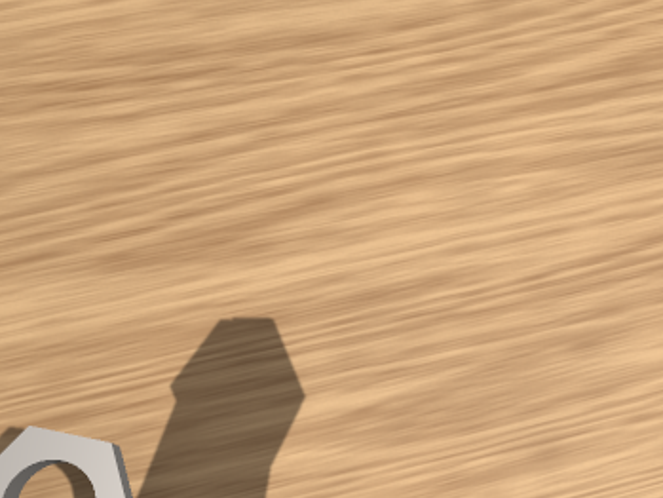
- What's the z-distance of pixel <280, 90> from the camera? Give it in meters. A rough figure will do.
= 0.24
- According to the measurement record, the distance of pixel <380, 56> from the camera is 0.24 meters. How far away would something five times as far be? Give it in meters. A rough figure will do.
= 1.2
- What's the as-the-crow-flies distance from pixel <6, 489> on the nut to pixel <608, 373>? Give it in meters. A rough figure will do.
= 0.12
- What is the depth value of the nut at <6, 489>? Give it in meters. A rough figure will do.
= 0.2
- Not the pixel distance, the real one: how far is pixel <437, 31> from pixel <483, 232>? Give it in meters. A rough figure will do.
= 0.05
